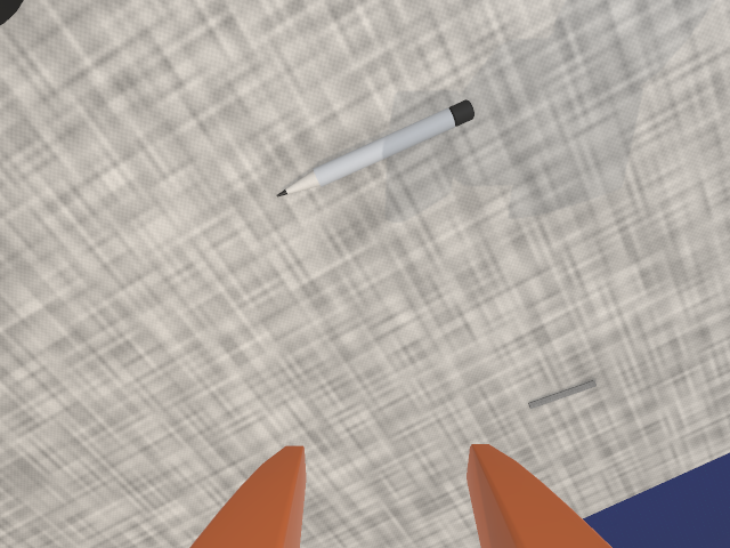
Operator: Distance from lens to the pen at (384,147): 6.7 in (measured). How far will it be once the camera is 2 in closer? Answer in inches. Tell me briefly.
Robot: It works out to 4.7 in.
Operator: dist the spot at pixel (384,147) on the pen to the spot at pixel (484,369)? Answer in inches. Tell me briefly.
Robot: 4.5 in
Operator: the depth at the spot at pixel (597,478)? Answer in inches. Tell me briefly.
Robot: That's 9.7 in.
